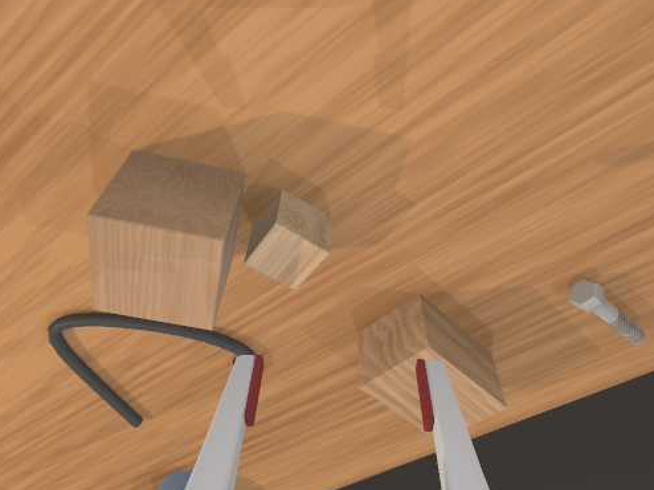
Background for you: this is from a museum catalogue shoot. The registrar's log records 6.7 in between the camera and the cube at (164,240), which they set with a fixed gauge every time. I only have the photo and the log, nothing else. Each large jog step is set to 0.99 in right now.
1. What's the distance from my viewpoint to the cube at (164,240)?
6.7 in
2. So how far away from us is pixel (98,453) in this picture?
about 13.3 in
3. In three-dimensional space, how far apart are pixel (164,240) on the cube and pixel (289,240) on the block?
about 1.8 in
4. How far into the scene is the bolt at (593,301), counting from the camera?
about 8.9 in
